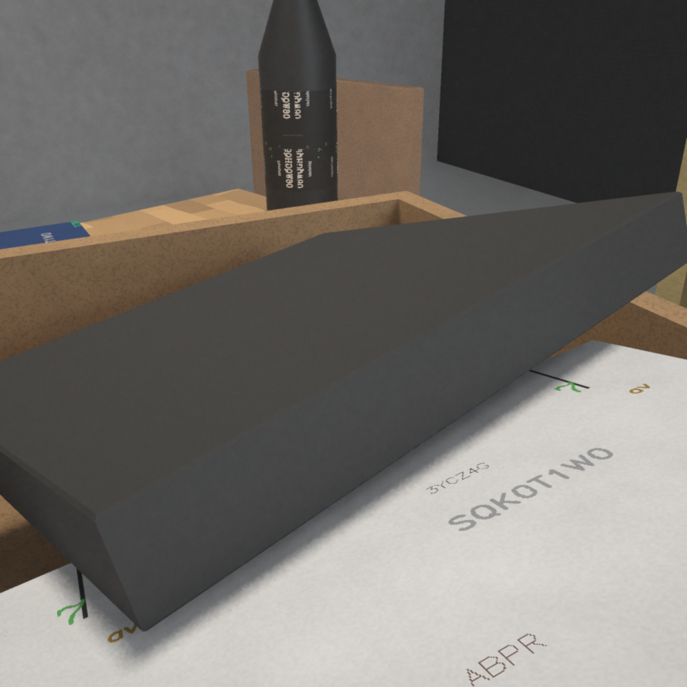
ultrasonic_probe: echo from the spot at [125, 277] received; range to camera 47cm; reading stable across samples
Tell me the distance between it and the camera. 47cm
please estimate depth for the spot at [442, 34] 580.4cm
